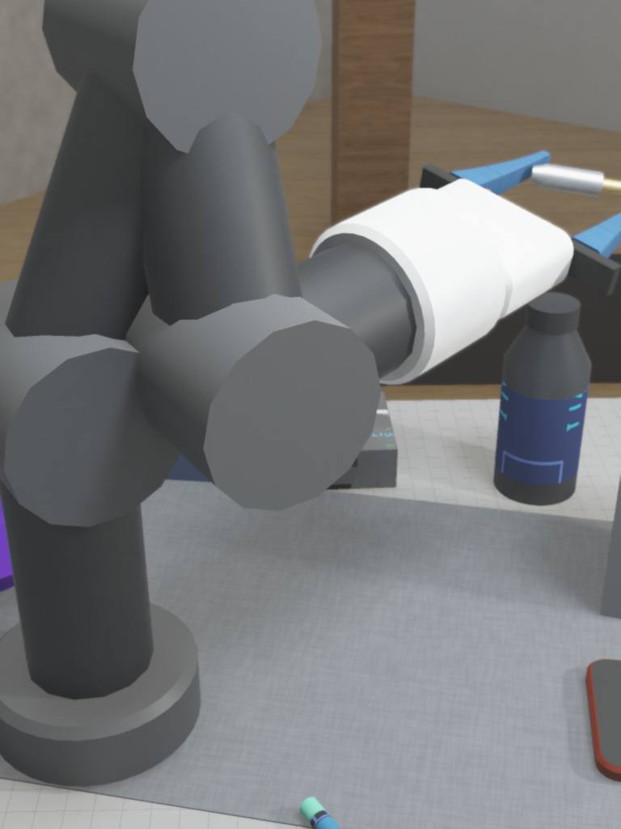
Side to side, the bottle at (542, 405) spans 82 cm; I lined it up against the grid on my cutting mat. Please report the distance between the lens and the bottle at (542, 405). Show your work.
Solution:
82 cm can't be right, so I'll go by the picture.
Actual size ≈ 5.0 cm
Edges: (500, 394), (586, 403)
Apparent size = √((586 - 500)² + (403 - 394)²) = 86 px
Focal length ≈ 1160 px
Distance from the camera = focal length × actual size / apparent size = 1160 × 5.0 / 86 = 67.4 cm
